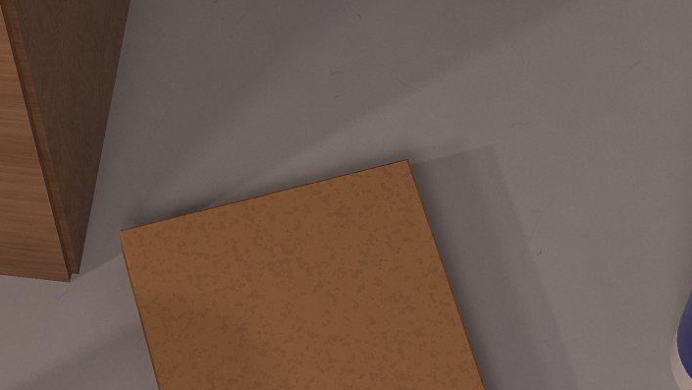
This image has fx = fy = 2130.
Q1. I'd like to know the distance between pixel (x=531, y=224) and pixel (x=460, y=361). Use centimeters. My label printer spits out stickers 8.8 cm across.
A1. 7 centimeters.

